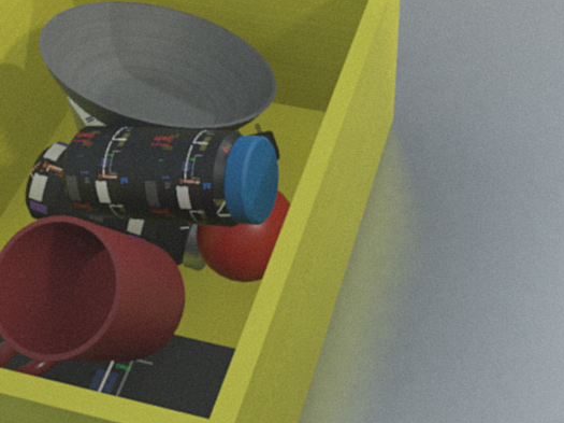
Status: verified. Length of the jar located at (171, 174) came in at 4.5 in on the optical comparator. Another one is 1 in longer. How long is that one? 5.5 in
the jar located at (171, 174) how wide 1.9 in
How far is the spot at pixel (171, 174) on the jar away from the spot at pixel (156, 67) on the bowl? 6.4 in
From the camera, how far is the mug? 17.2 in
